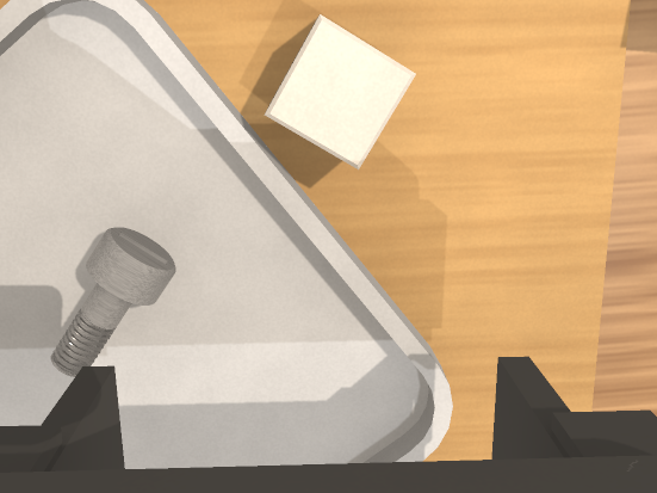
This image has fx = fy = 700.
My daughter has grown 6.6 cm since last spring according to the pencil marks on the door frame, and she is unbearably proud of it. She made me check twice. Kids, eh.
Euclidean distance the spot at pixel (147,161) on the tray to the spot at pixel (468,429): 11.5 cm
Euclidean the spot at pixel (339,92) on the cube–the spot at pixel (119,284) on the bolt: 6.6 cm
